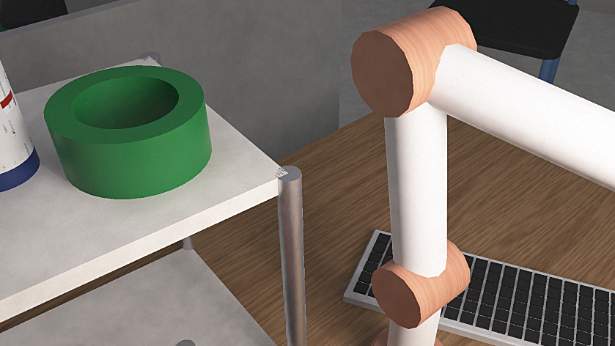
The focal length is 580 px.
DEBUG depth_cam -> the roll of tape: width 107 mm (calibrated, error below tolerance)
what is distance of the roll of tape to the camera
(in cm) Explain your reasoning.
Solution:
Real span = 10.7 cm (given)
Opposite edges: (53, 144), (207, 120)
Span in pixels = √((207 - 53)² + (144 - 120)²) = 156 px
Depth = focal length × real span / span in pixels = 580 × 10.7 / 156 = 39.8 cm
